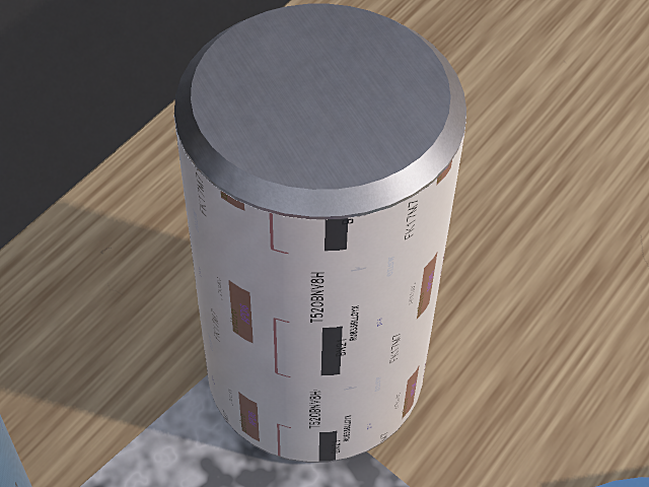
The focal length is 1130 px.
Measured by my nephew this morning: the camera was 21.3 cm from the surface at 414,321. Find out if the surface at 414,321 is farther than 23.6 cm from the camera No.
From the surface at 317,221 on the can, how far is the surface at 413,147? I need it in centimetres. 2
